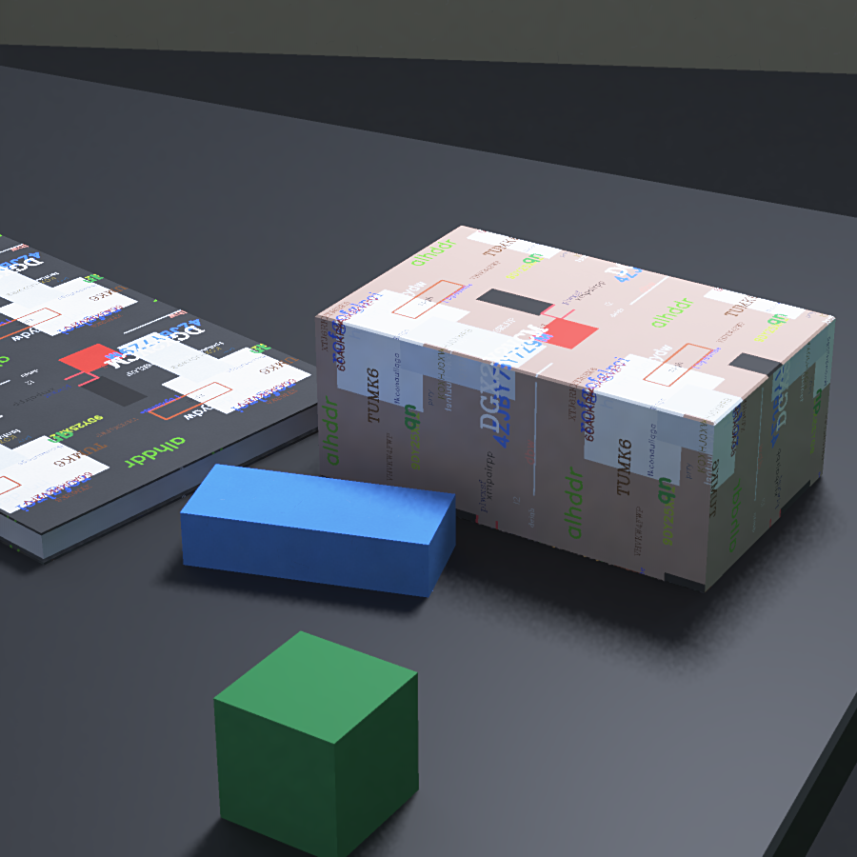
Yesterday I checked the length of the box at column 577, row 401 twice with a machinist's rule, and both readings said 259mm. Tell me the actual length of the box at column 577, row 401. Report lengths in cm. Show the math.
True size ≈ 25.9 cm (as stated)
So the length is 25.9 cm.
